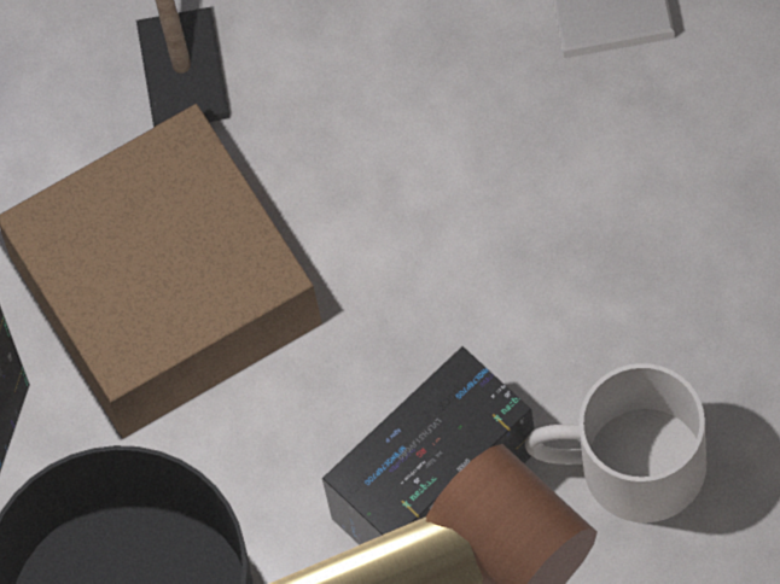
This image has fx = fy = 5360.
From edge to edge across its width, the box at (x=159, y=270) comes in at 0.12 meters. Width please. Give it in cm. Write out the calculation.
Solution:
Physical span ≈ 12.0 cm (your figure)
So the width is 12.0 cm.
